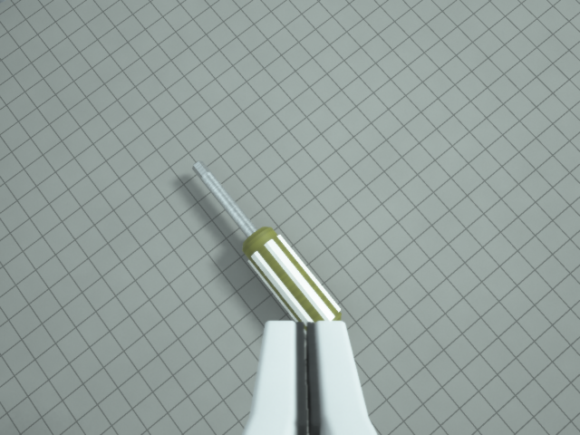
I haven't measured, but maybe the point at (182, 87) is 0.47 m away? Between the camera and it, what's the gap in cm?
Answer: 27.9
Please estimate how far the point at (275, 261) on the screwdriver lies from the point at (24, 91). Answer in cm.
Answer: 21.5
